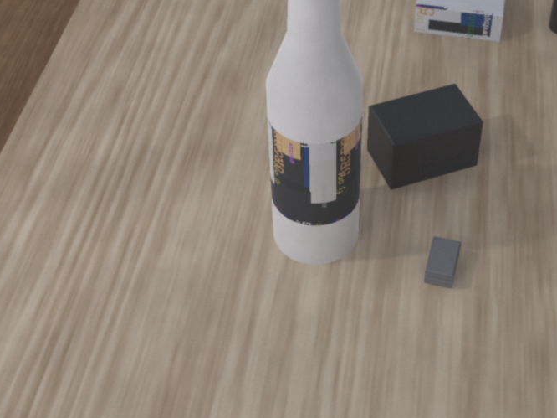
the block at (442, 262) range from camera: 67.9 centimeters
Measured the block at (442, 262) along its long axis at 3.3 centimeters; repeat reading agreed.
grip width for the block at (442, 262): 1.9 centimeters
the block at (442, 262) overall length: 3.3 centimeters
